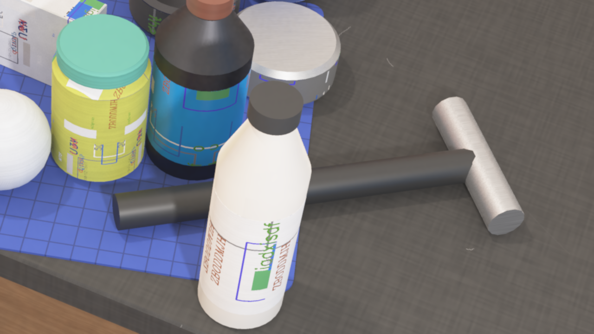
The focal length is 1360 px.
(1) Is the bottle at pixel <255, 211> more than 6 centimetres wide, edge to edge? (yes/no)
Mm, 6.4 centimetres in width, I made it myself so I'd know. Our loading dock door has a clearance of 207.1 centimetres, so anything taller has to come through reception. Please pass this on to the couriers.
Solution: Yes.
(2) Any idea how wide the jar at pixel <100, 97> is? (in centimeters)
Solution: 7.4 centimetres.
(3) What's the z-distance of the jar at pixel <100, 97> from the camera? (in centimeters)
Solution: 102.2 centimetres.
